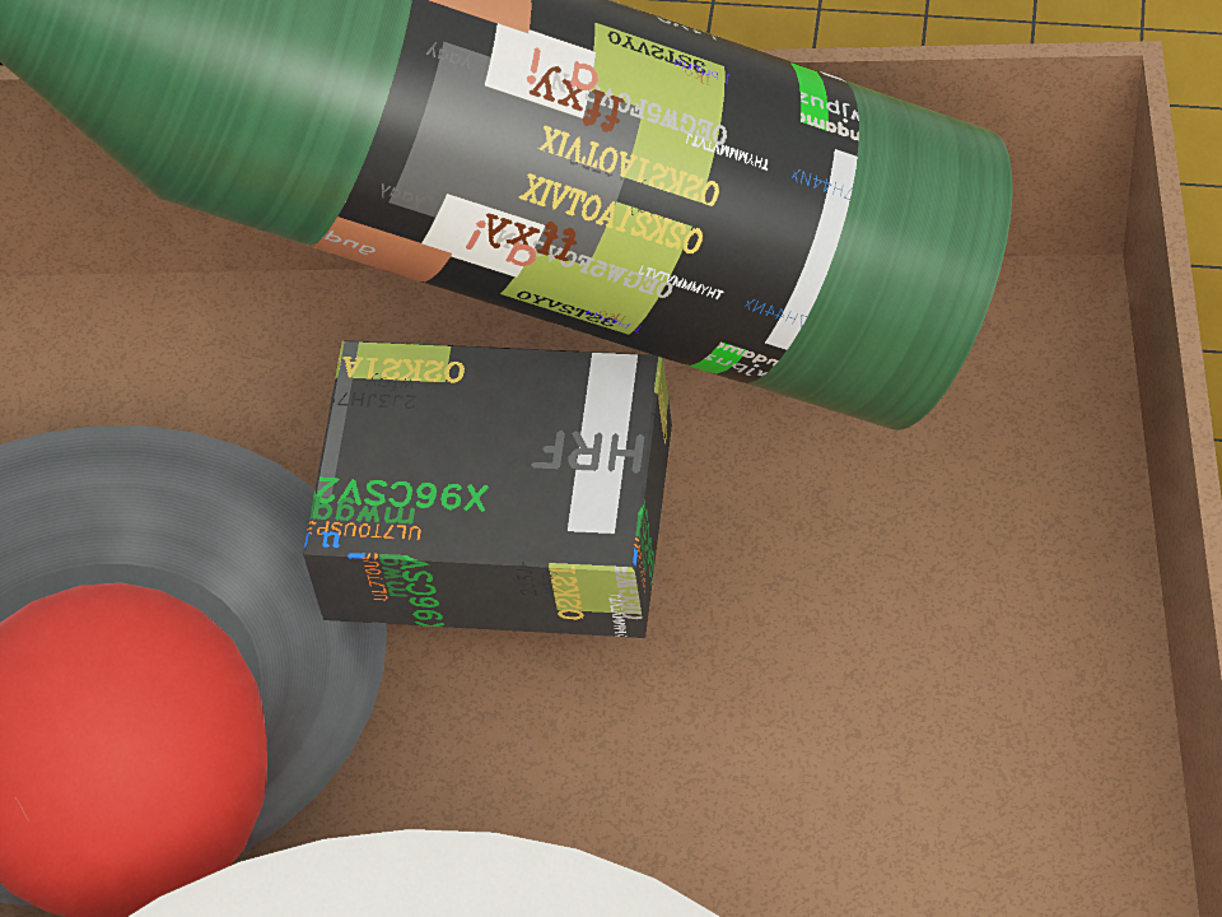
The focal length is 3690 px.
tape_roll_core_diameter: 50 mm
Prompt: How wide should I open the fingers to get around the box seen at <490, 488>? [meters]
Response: 0.082 metres

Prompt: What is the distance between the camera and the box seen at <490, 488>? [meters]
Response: 0.866 metres

